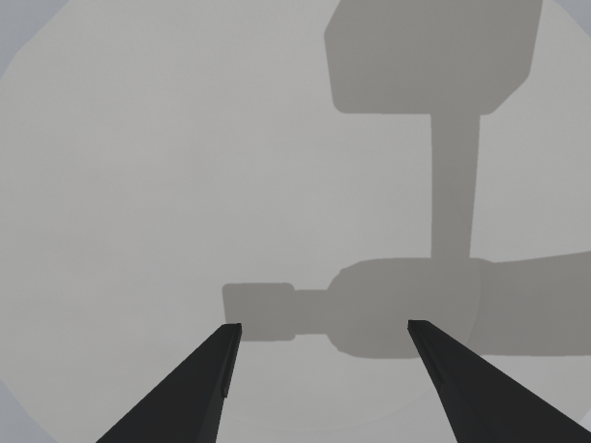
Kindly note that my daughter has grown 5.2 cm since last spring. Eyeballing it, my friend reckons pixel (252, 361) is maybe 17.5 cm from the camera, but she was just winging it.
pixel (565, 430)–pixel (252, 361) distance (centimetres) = 11.5
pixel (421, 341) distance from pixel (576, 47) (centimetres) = 10.3
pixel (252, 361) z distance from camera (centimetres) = 15.3
